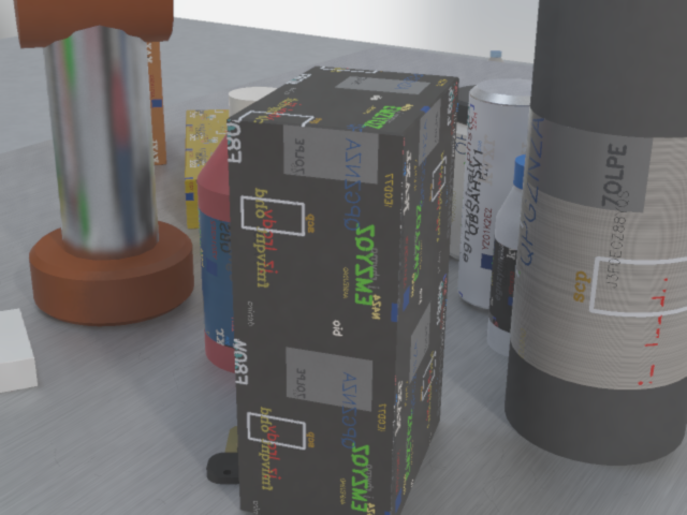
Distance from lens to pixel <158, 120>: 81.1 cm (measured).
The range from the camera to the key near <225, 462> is 42.4 cm.
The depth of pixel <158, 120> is 81.1 cm.
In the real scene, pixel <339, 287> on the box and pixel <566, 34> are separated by 13.3 cm, point to point.
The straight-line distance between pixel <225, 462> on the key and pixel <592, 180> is 19.2 cm.
